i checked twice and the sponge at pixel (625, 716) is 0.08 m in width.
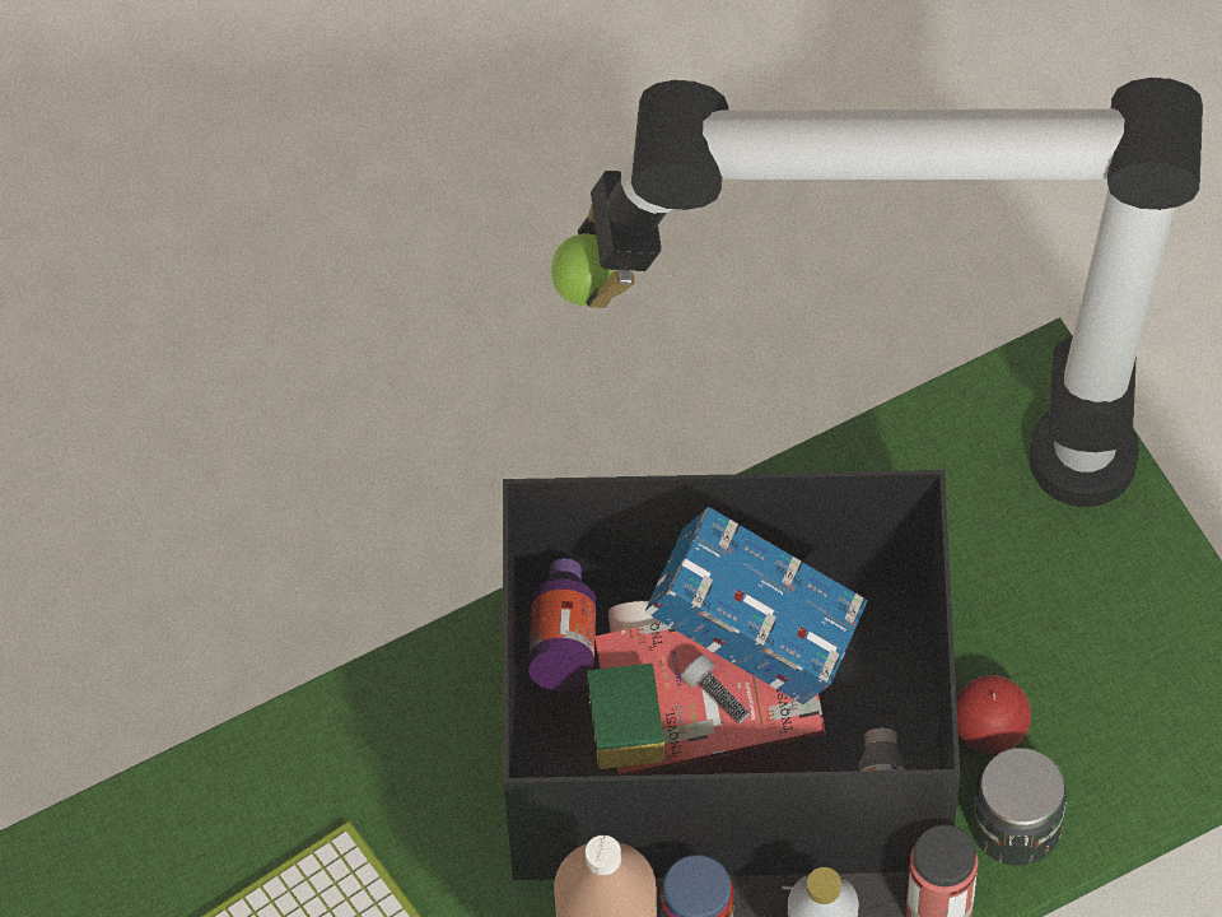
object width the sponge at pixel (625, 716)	0.08 m
